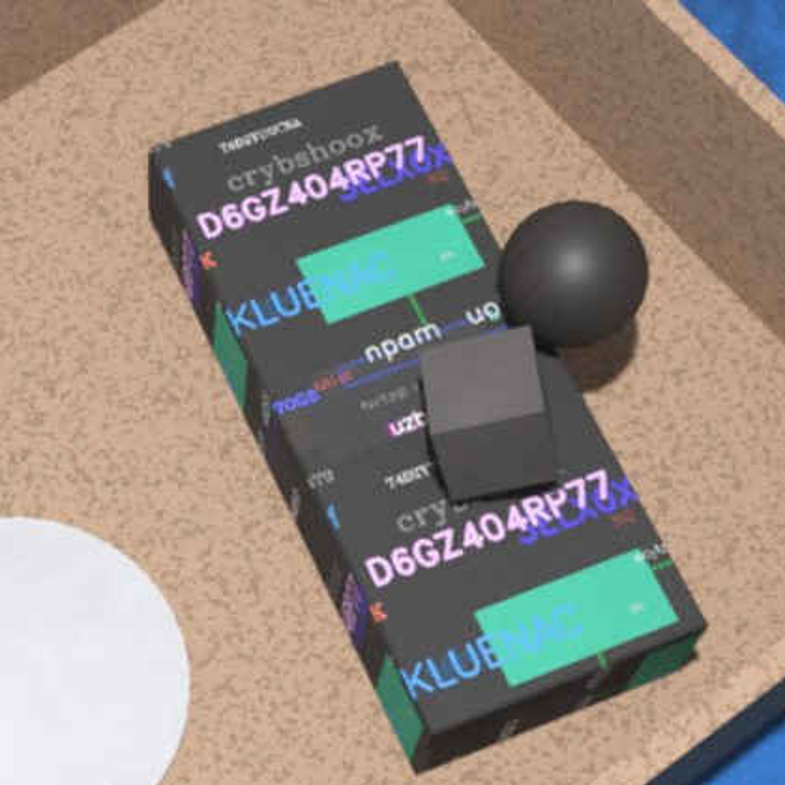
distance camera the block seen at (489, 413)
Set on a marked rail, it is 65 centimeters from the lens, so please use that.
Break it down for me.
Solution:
Depth ≈ 65.0 cm (given)
There's nothing to calculate: the depth is 65.0 cm.
